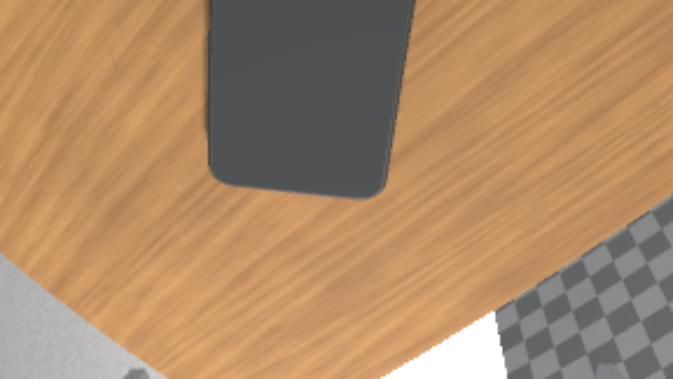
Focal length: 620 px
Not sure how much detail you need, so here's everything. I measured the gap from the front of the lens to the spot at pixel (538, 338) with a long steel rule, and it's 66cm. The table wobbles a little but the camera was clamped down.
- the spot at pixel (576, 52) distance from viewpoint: 19.9cm
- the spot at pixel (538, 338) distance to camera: 66cm
